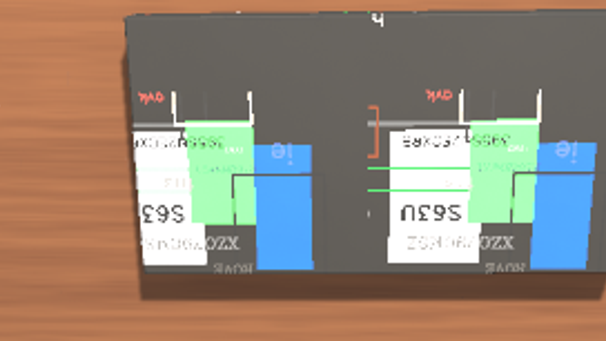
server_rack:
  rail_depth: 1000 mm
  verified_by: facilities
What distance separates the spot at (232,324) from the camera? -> 379 mm
